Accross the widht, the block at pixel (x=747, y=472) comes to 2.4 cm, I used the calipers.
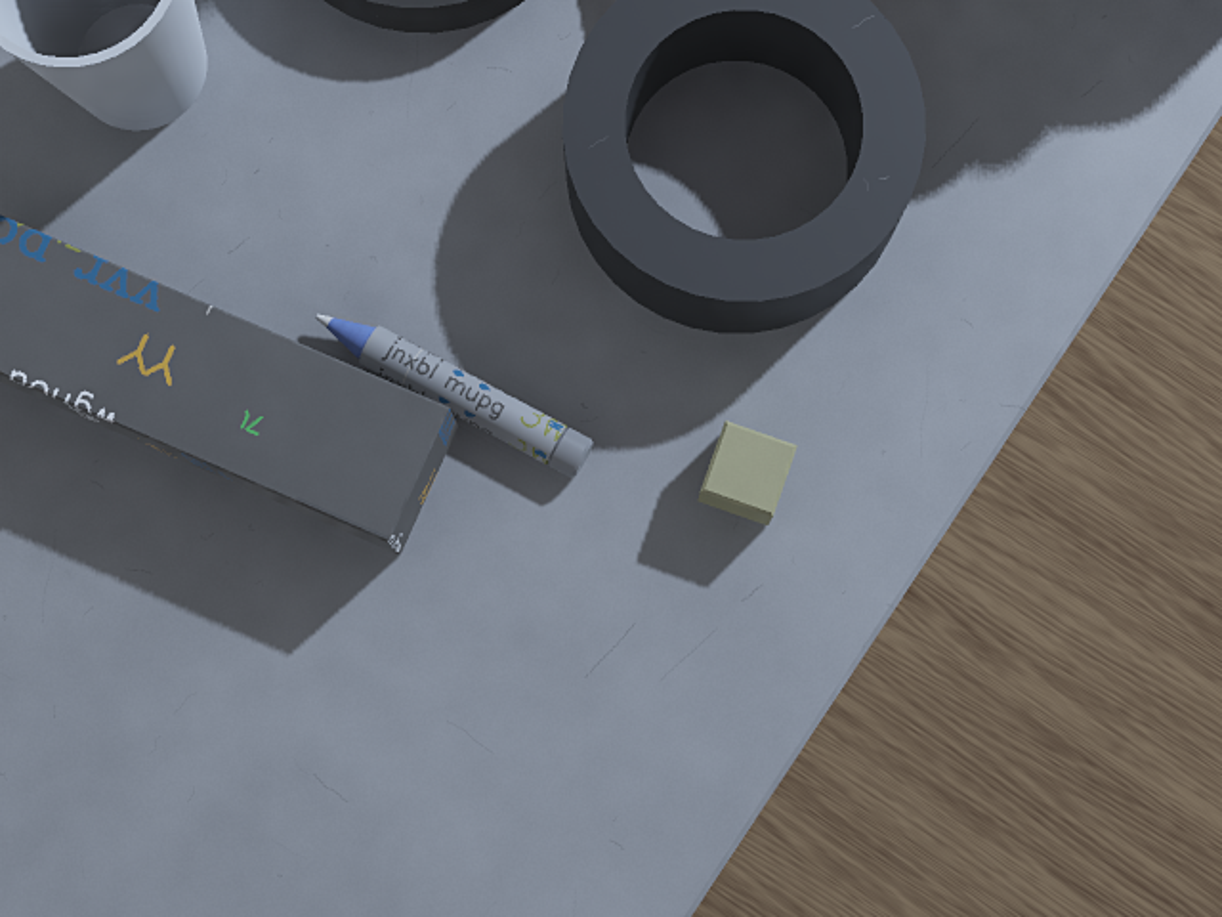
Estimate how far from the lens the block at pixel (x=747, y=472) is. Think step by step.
Actual span = 2.4 cm (as stated)
Edges: (711, 460), (781, 485)
Span in the image = sqrt((781 - 711)^2 + (485 - 460)^2) = 74 px
Focal length: about 2110 px
Distance = focal length * actual span / span in the image = 2110 * 2.4 / 74 = 68.4 cm
